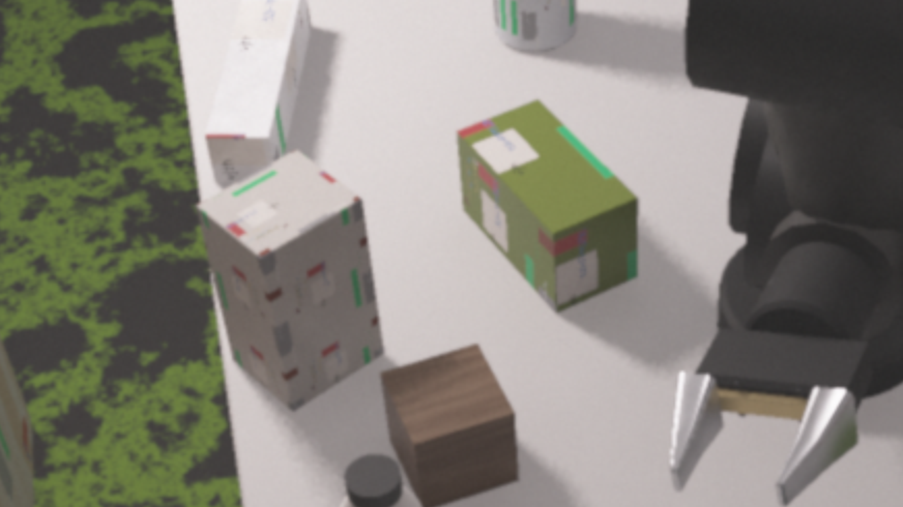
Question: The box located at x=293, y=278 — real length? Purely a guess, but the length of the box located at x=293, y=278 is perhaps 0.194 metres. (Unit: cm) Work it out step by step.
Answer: Distance: about 106.3 cm
Edges: (269, 164), (324, 391)
Apparent size = sqrt((324 - 269)^2 + (391 - 164)^2) = 234 px
Focal length: about 1700 px
Real size = distance * apparent size / focal length = 106.3 * 234 / 1700 = 14.6 cm
